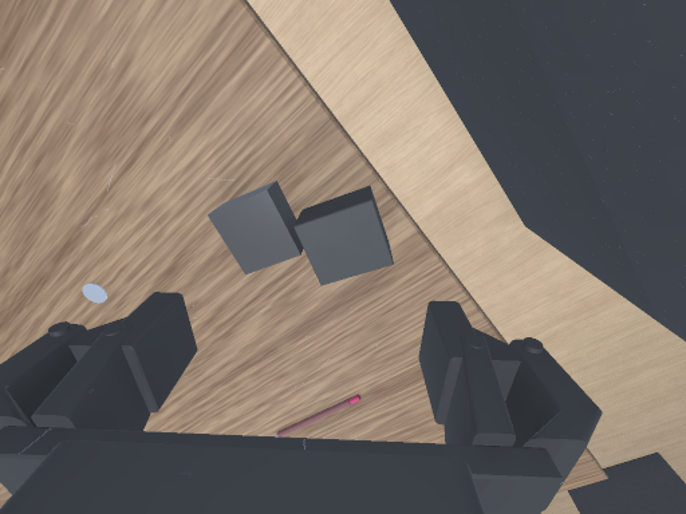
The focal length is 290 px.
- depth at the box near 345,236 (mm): 217
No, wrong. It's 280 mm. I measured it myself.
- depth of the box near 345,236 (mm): 280
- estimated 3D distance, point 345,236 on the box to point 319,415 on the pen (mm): 342
